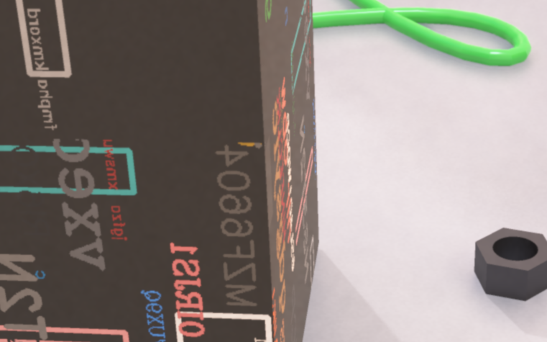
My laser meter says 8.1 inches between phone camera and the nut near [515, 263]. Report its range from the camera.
8.1 inches
